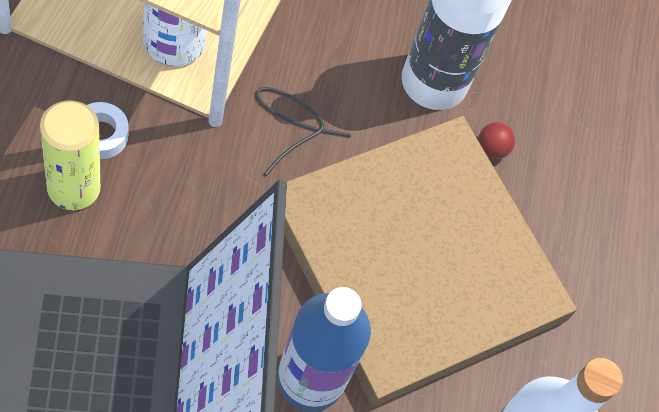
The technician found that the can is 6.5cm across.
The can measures 6.5cm across.
